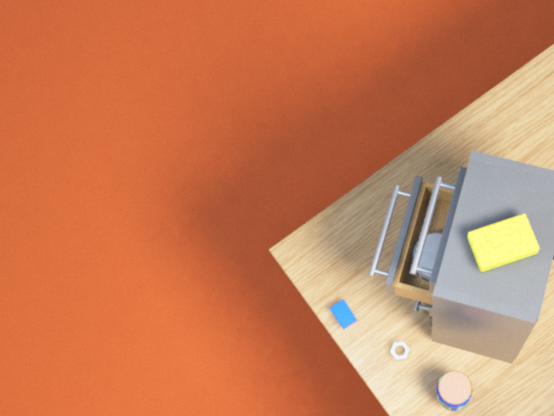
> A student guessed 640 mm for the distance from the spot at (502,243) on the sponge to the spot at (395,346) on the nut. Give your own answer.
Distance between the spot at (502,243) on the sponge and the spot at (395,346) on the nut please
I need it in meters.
0.47 meters
